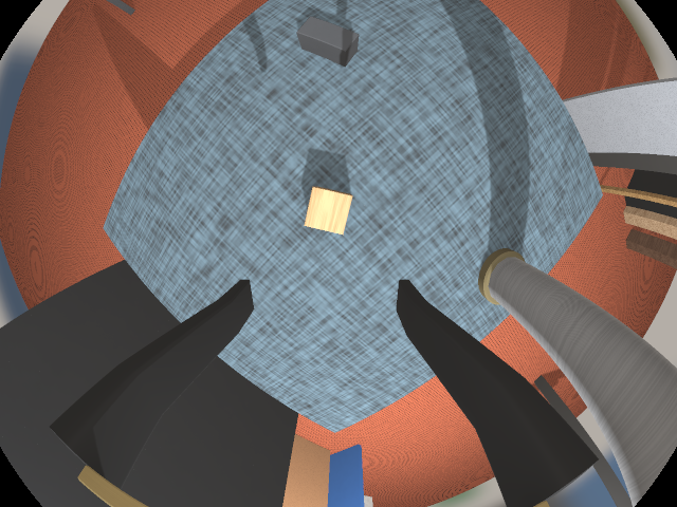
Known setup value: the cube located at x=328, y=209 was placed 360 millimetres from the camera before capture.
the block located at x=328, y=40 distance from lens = 280 millimetres
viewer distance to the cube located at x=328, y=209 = 360 millimetres
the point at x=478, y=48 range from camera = 313 millimetres
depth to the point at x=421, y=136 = 380 millimetres
